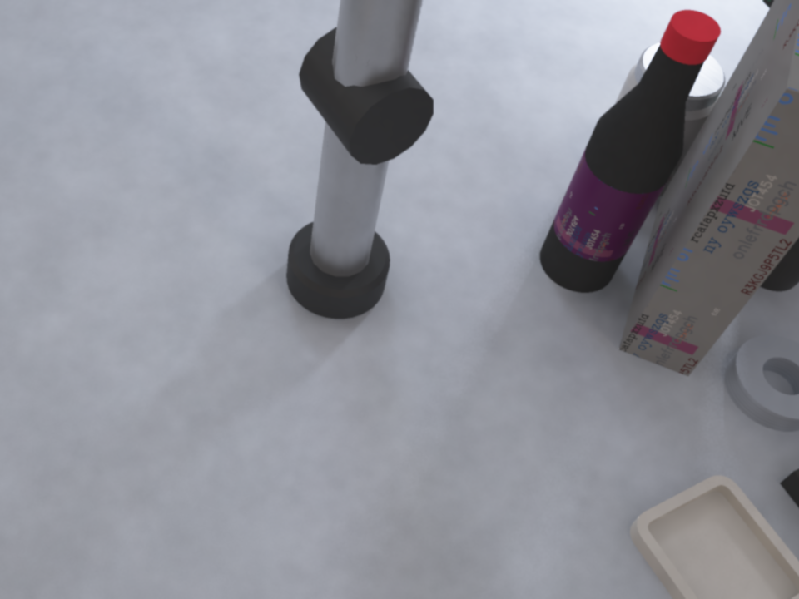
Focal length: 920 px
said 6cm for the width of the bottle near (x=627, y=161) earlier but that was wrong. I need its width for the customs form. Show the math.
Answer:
Distance ≈ 61.5 cm
Opposite edges: (594, 128), (672, 171)
Size in pixels = √((672 - 594)² + (171 - 128)²) = 89 px
True size = distance × size in pixels / focal length = 61.5 × 89 / 920 = 5.9 cm
